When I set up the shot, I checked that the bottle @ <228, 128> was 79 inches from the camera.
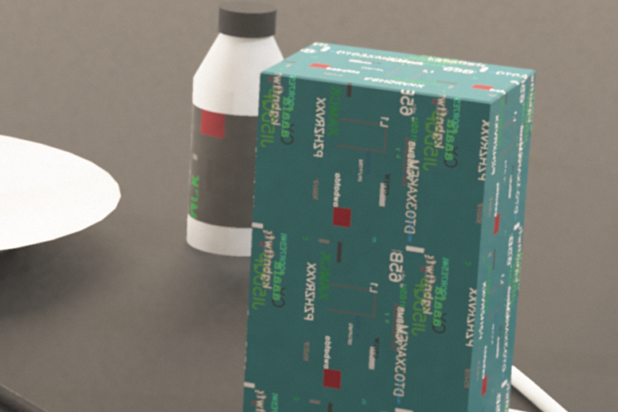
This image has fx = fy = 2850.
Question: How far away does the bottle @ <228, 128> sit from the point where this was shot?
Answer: 79 inches.

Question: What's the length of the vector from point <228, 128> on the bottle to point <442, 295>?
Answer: 17.9 inches.

